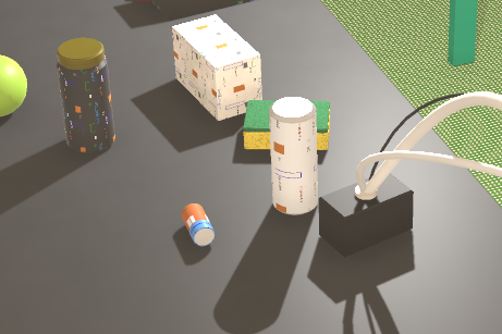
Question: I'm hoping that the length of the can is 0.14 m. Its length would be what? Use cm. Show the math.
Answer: Distance from the camera ≈ 166.0 cm
Endpoints: (292, 97), (294, 214)
Size in pixels = √((294 − 292)² + (214 − 97)²) = 117 px
Focal length ≈ 1450 px
Actual size = distance from the camera × size in pixels ÷ focal length = 166.0 × 117 ÷ 1450 = 13.4 cm
